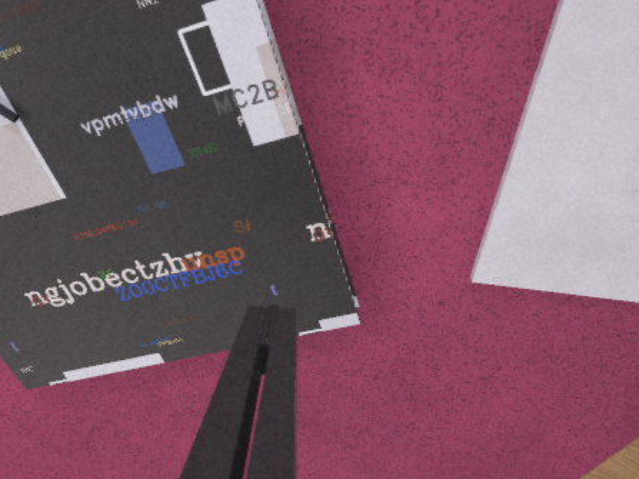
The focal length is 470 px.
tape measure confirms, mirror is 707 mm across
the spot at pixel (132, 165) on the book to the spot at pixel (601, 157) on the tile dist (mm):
161
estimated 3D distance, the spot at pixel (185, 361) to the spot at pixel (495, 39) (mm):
185
